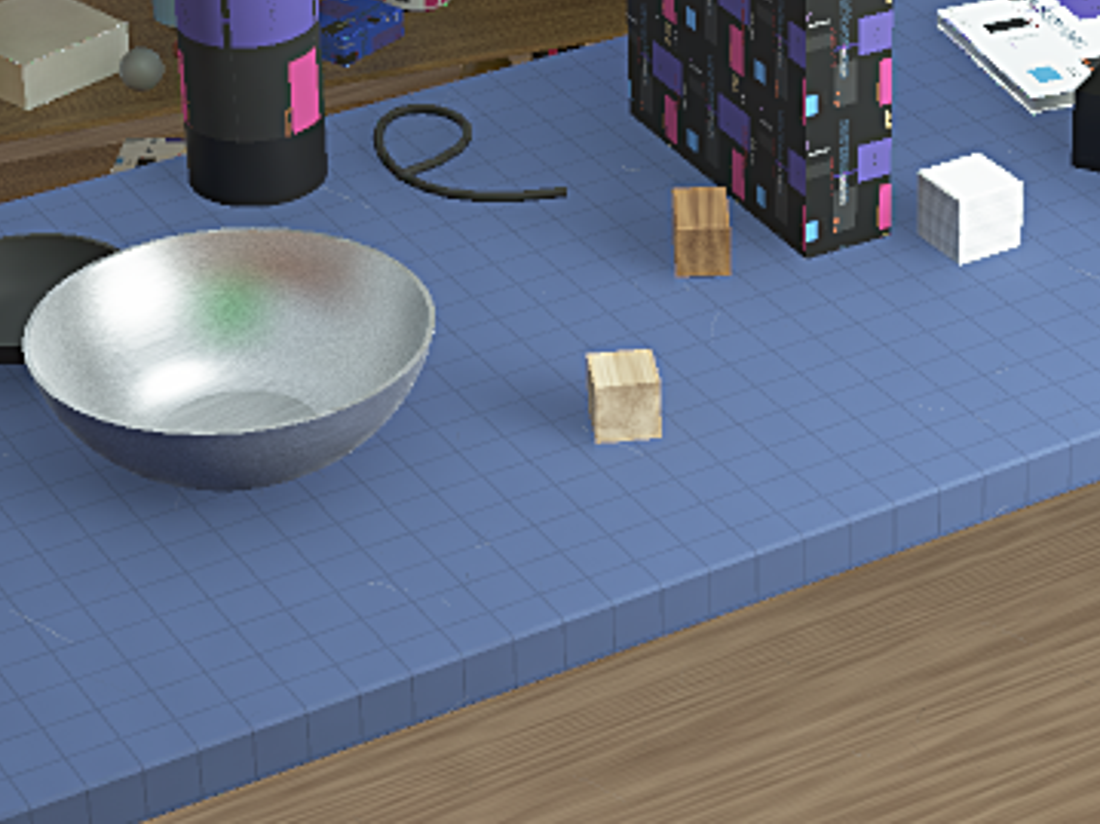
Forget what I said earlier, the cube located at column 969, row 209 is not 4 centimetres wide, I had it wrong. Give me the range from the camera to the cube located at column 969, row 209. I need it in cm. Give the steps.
True size ≈ 5.4 cm
Opposite edges: (917, 208), (1018, 208)
Apparent size = 1018 − 917 = 101 px
Focal length ≈ 3940 px
Distance = focal length × true size / apparent size = 3940 × 5.4 / 101 = 210.7 cm
